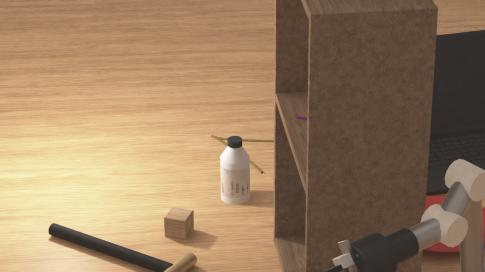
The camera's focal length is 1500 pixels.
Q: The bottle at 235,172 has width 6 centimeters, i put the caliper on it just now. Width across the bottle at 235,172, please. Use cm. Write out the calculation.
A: Real span = 6.0 cm, as given
Answer: 6.0 cm
